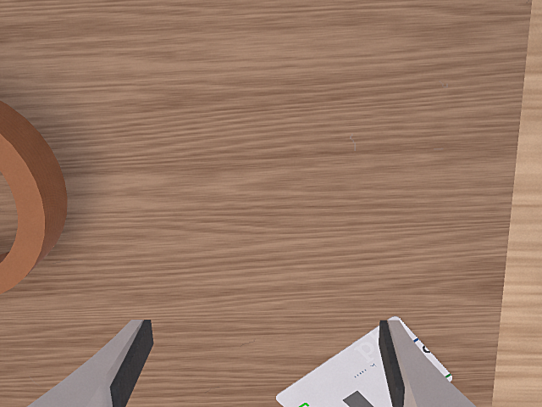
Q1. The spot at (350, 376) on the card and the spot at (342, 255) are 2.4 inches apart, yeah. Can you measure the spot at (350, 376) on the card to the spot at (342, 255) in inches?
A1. 2.4 inches

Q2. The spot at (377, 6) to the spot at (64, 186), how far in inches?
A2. Approximately 5.4 inches

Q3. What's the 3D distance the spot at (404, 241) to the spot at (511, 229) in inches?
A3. Approximately 1.7 inches

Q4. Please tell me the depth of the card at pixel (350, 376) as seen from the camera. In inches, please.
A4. Approximately 9.4 inches

